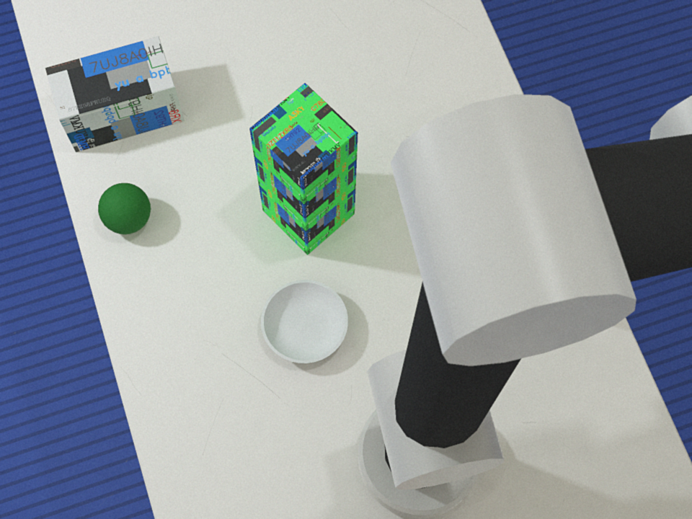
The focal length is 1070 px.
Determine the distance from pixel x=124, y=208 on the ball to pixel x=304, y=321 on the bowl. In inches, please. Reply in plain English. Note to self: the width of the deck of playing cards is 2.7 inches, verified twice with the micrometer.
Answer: A string stretched from pixel x=124, y=208 on the ball to pixel x=304, y=321 on the bowl would measure 8.7 inches.
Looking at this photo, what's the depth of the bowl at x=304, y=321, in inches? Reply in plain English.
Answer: Along the camera's viewing axis, the bowl at x=304, y=321 is 44.3 inches out.
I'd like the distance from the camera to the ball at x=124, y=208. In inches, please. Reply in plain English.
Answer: Seen from the camera, the ball at x=124, y=208 lies at a depth of 43.9 inches.
